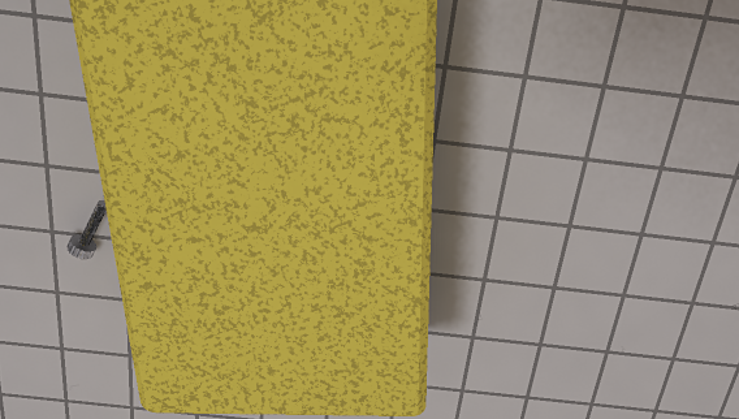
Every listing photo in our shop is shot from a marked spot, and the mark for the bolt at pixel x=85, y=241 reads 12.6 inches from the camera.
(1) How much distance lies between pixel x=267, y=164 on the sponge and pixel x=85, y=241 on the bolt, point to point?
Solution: 4 inches
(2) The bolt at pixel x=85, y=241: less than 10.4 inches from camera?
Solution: No
